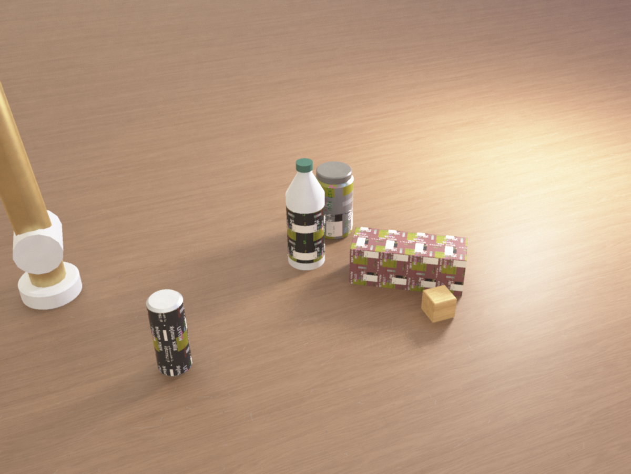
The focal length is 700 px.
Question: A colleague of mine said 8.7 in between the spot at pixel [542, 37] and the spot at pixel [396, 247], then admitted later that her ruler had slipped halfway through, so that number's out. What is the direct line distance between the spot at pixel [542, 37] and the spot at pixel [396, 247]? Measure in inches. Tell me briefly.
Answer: I get 59.4 in.

